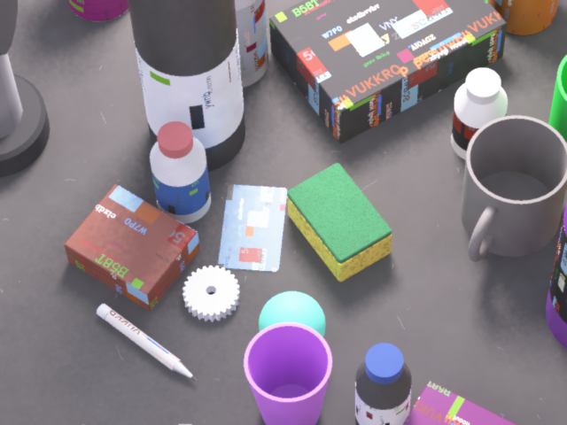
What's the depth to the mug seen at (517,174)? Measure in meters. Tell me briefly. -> It's about 1.68 m away.
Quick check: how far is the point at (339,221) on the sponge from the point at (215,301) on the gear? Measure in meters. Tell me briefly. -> I'd say 0.13 m.
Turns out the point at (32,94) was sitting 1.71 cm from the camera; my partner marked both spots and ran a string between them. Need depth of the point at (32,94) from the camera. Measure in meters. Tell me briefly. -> I think there's been a mix-up: it looks like 1.71 m, not 1.71 cm.
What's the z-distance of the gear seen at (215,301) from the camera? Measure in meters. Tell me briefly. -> The camera is 1.62 m from the gear seen at (215,301).
